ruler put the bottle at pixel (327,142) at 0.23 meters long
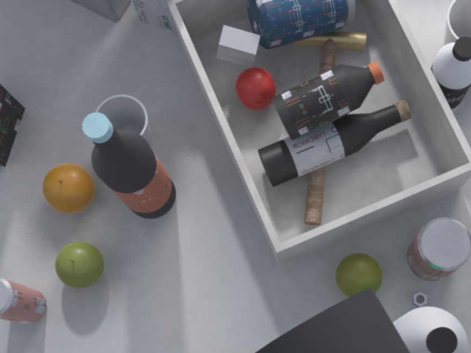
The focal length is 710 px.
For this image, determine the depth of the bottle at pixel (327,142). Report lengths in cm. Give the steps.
Real span = 23.0 cm (given)
Edge pixels: (264, 169), (409, 108)
Span in the image = √((409 - 264)² + (169 - 108)²) = 157 px
Distance = focal length · real span / span in the image = 710 · 23.0 / 157 = 104.0 cm
